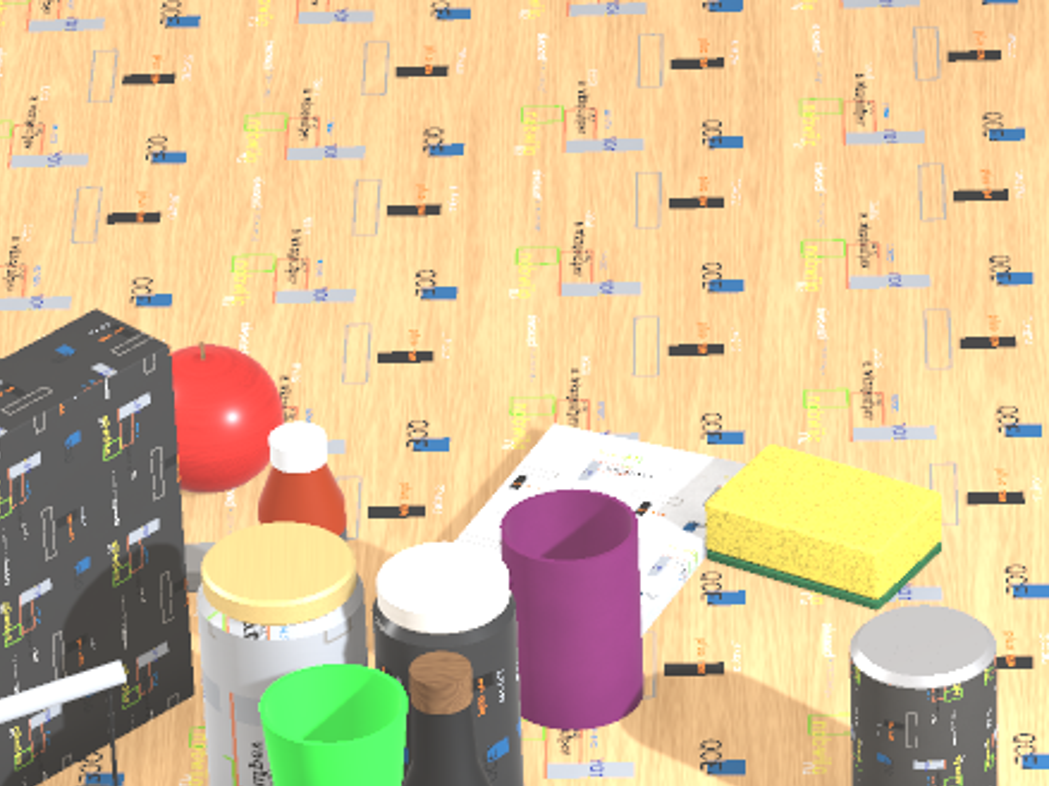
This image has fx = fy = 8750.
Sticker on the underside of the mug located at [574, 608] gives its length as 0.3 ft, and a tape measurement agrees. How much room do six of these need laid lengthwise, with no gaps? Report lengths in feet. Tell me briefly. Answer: Going by the figure you gave, it's 1.8 ft.
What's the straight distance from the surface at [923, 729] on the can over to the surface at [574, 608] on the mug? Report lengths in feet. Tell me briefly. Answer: It comes to 0.5 ft.
